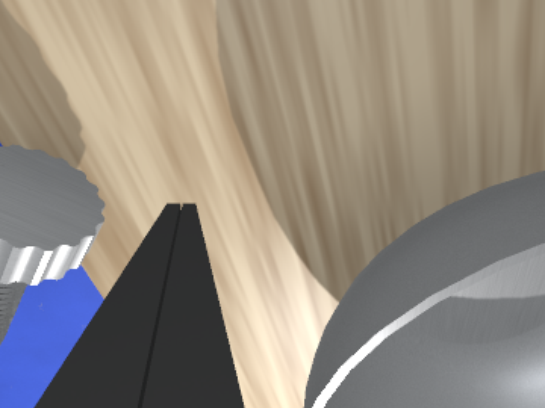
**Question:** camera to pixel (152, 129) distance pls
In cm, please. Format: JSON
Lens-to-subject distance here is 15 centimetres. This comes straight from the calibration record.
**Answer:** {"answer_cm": 15}

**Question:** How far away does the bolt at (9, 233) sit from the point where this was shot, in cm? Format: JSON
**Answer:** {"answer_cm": 11.6}

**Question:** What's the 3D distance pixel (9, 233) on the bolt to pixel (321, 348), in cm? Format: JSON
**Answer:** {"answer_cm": 10}

